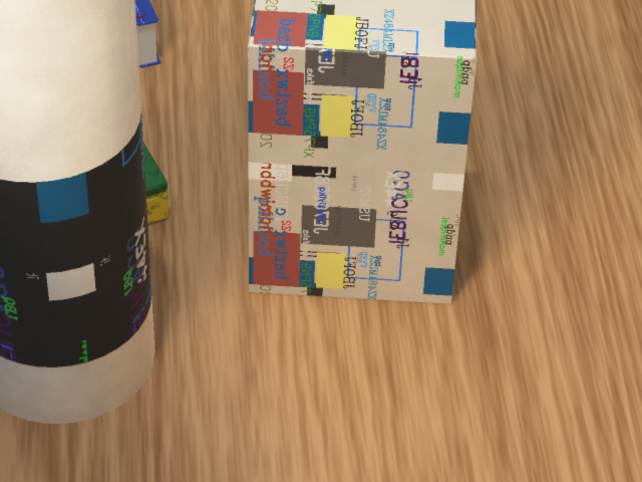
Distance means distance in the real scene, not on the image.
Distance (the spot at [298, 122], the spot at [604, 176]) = 9 inches
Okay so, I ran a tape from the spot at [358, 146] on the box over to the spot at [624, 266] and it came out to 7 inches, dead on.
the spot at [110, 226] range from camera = 32 inches
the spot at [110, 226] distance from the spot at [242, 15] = 13 inches
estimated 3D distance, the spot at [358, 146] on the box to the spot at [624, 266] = 7 inches
